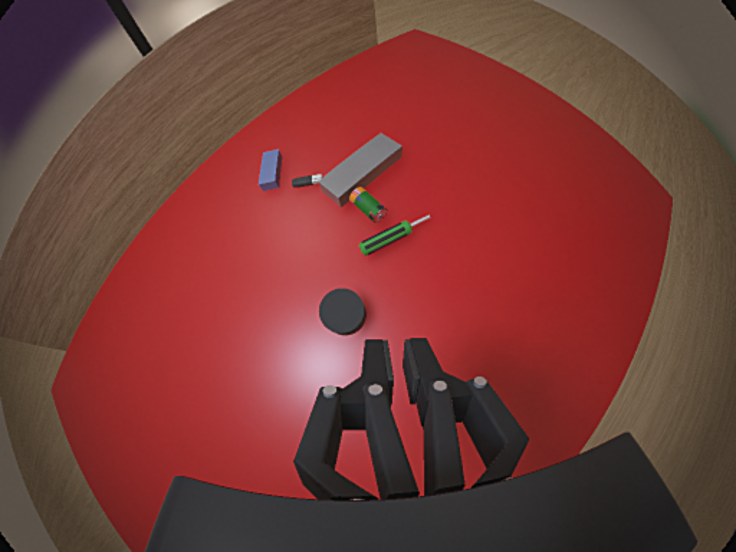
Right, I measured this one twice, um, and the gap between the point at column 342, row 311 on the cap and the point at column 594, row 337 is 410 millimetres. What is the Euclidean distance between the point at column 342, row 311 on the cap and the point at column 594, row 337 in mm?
410 millimetres
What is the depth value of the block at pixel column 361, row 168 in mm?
approx. 435 millimetres
